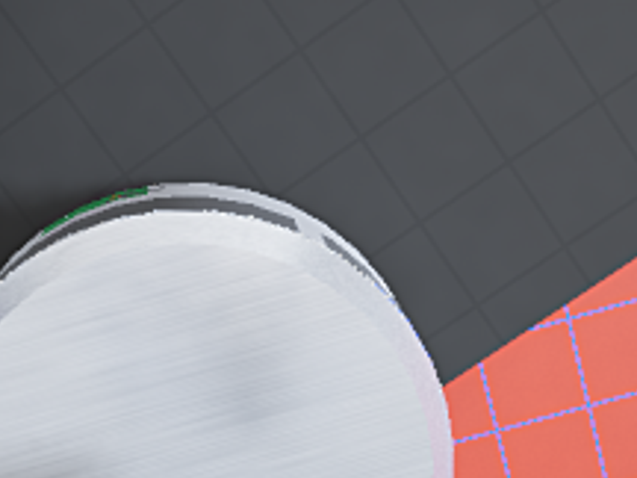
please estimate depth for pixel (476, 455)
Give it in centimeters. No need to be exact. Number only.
22
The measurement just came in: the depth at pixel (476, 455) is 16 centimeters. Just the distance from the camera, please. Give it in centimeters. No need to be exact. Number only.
16
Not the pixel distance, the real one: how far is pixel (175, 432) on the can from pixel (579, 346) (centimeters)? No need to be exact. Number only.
6
